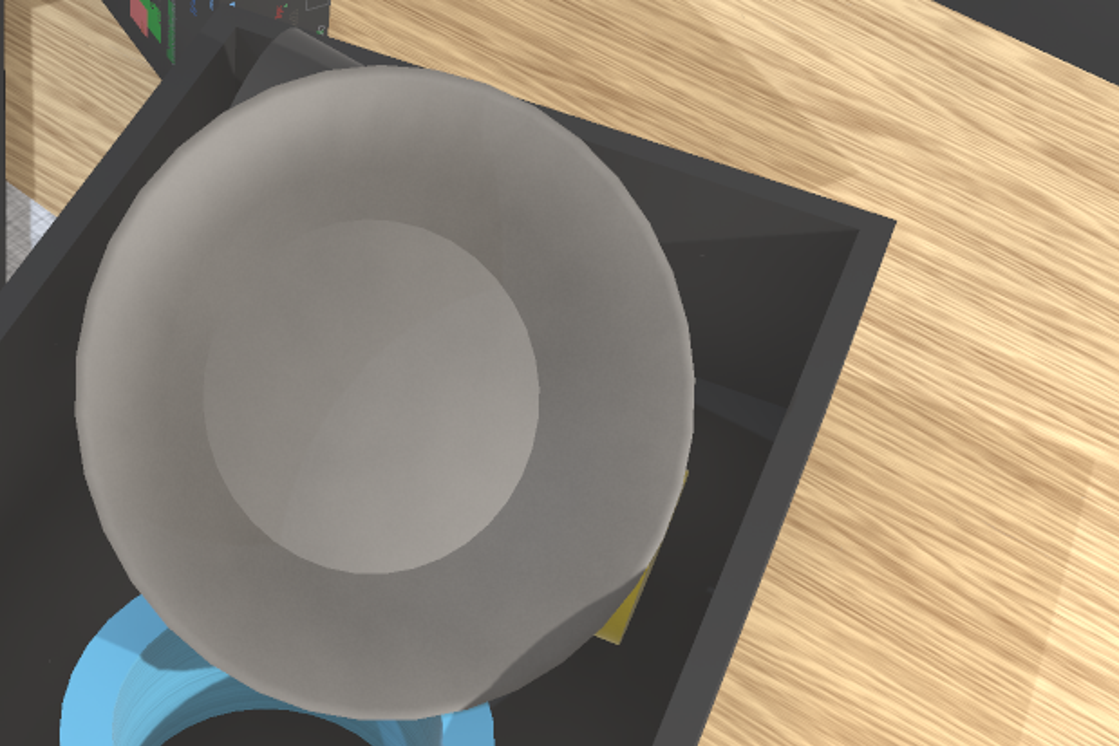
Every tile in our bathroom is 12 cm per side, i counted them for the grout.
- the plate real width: 14.7 cm.
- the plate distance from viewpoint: 49.6 cm.
